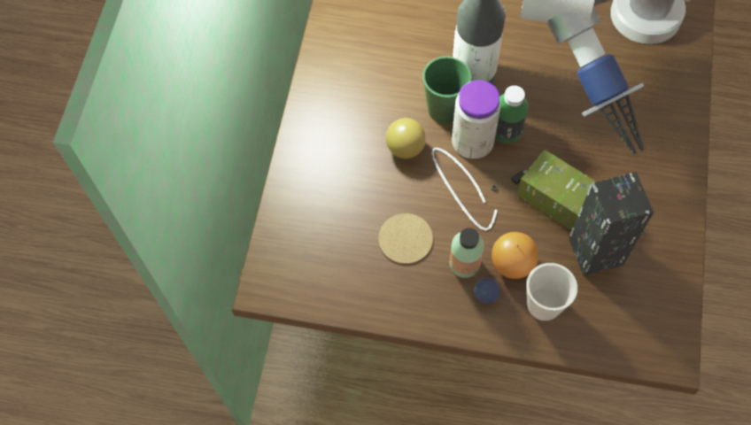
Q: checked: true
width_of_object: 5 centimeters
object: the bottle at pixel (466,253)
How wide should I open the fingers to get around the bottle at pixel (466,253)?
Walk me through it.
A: True size ~ 5.0 cm (your figure)
Answer: 5.0 cm
